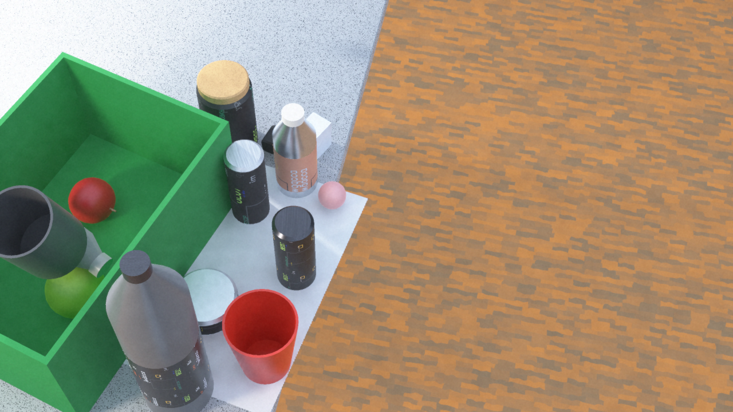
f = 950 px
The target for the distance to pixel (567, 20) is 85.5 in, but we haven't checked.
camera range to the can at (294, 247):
46.3 in
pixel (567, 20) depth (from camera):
109.6 in
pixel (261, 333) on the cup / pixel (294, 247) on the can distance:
5 in
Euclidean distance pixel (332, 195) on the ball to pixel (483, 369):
38.6 in
